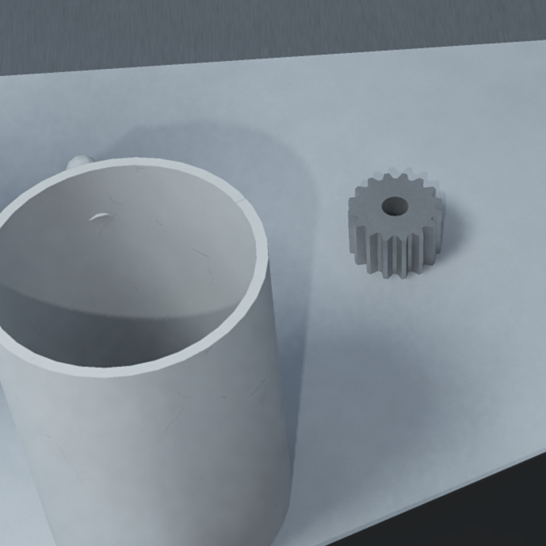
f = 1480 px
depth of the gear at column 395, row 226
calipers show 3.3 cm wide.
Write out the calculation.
True size ≈ 3.3 cm (your figure)
Edge pixels: (349, 226), (441, 226)
Size in pixels = 441 − 349 = 92 px
Depth = focal length × true size ÷ size in pixels = 1480 × 3.3 ÷ 92 = 53.1 cm
